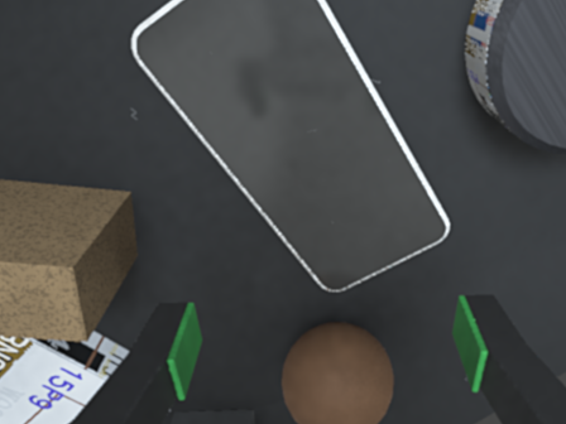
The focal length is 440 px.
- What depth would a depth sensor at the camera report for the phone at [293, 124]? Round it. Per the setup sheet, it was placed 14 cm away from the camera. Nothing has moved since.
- 14 cm
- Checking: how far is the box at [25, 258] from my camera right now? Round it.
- about 13 cm
